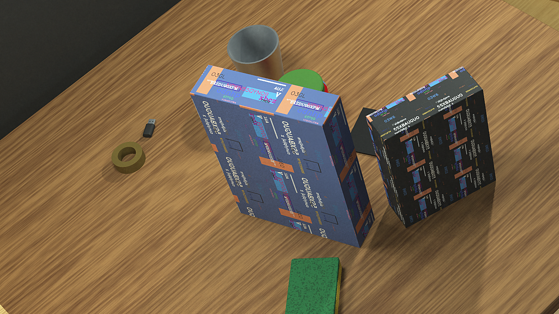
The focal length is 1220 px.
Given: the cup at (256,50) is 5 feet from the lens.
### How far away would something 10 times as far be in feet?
50 feet

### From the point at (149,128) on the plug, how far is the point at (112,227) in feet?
0.5 feet

